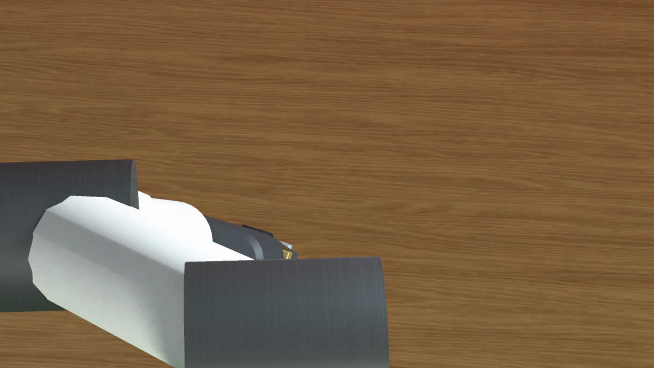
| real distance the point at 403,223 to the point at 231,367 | 1646 mm |
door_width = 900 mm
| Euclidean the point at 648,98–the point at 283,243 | 1470 mm |
